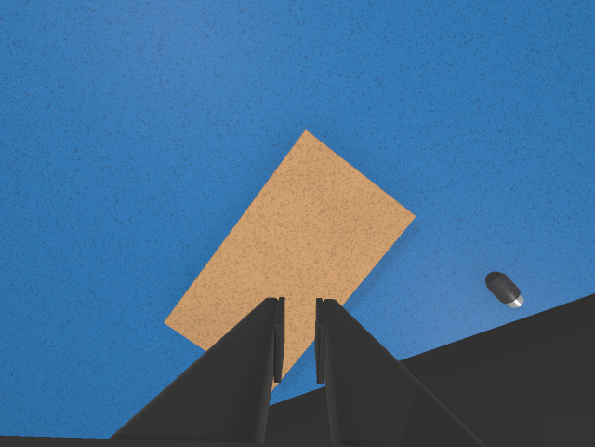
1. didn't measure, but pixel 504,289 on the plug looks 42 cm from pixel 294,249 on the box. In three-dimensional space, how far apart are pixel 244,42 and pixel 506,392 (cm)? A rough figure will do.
~83 cm
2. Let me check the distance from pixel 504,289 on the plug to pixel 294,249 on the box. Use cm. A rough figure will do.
~23 cm
